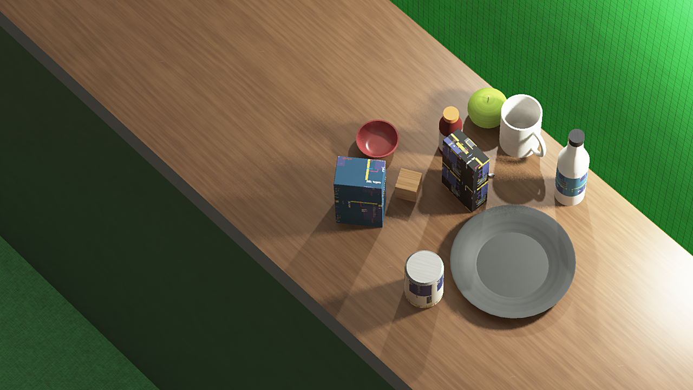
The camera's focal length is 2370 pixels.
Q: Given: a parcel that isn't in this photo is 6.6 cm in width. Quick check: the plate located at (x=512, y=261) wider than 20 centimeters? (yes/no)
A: yes
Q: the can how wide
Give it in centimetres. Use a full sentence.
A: The width across the can works out to 7 centimeters.
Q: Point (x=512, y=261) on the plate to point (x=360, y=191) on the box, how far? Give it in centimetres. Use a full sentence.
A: Measured point to point, point (x=512, y=261) on the plate and point (x=360, y=191) on the box are 33 centimeters apart.
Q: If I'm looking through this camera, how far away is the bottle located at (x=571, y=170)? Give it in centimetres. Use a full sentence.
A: In camera coordinates, the bottle located at (x=571, y=170) has a depth of 448 centimeters.
